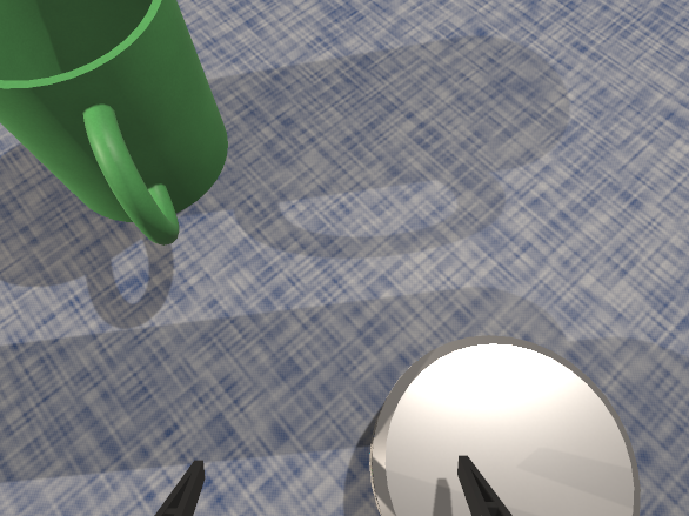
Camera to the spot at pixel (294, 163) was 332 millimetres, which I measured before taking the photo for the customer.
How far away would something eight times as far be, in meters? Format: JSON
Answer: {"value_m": 2.656}
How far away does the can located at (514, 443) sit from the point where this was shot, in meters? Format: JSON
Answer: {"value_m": 0.215}
